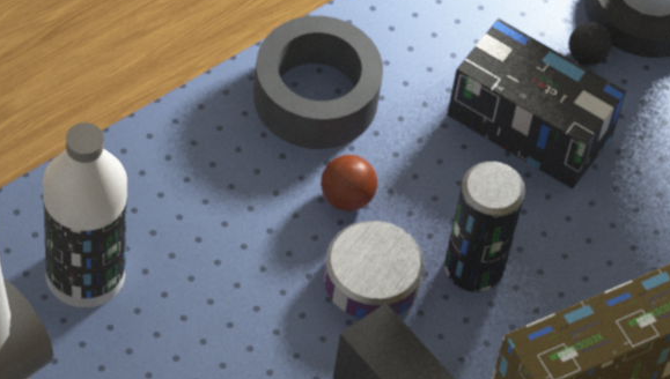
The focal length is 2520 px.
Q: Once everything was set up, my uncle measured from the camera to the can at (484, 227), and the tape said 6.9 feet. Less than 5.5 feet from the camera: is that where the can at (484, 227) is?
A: No
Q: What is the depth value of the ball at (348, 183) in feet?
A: The depth is 7.2 feet.
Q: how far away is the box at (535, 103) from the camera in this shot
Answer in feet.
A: 7.3 feet.
